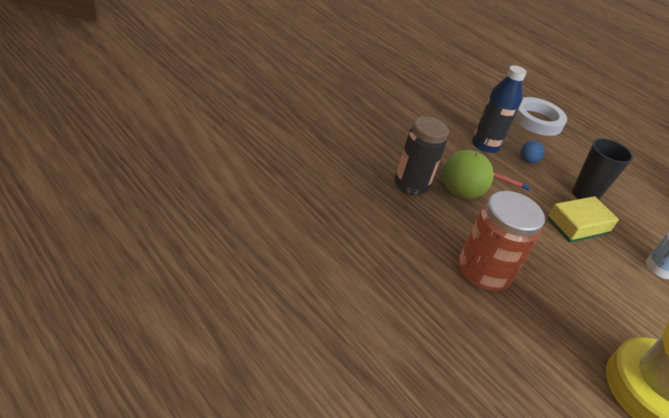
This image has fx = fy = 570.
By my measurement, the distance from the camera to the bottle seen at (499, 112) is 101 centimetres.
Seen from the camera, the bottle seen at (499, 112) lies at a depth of 101 centimetres.
